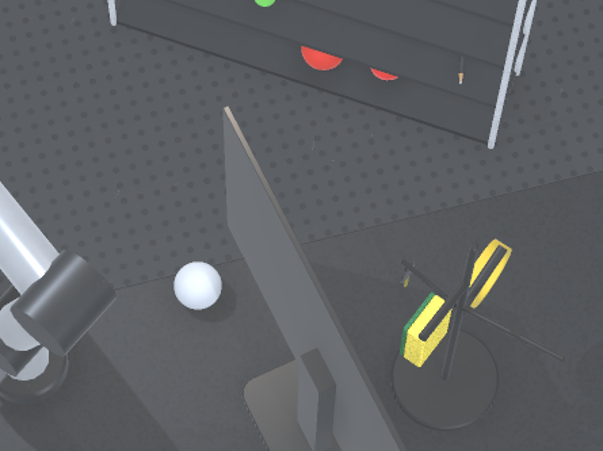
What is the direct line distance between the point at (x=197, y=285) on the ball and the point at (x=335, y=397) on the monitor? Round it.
roughly 33 cm
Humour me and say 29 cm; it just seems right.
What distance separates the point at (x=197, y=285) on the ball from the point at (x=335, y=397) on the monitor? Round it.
roughly 33 cm
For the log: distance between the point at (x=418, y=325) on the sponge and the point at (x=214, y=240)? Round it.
roughly 133 cm
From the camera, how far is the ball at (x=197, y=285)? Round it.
roughly 318 cm
